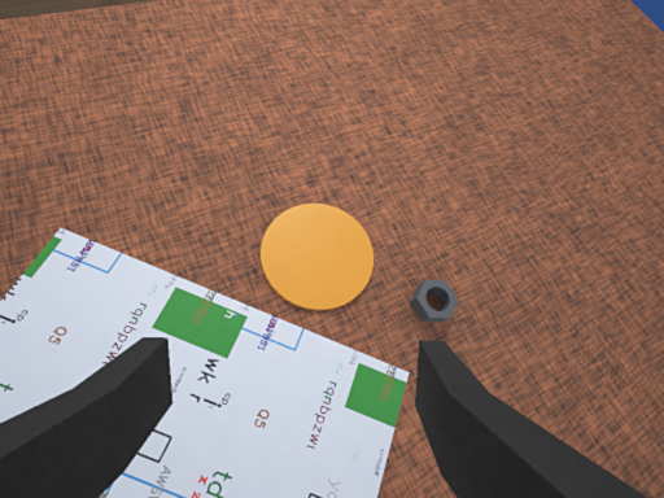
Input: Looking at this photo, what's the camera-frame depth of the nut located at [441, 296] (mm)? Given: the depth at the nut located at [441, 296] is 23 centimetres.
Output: You said it's 230 millimetres.
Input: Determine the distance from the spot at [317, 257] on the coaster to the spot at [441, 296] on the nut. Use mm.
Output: It comes to 84 millimetres.
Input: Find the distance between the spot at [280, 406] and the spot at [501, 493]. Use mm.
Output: Straight line: 161 millimetres.
